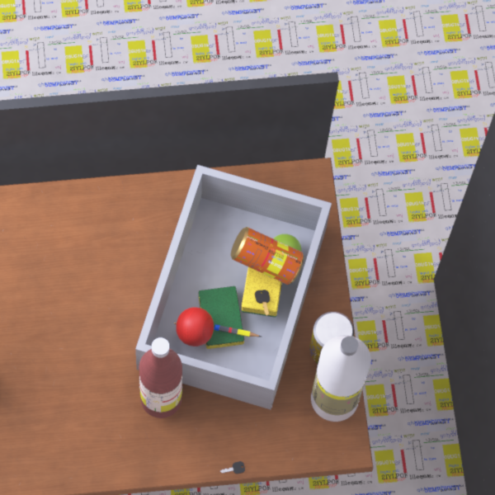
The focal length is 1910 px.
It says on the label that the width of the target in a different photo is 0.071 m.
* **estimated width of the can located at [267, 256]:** 0.06 m
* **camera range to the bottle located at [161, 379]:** 3.33 m
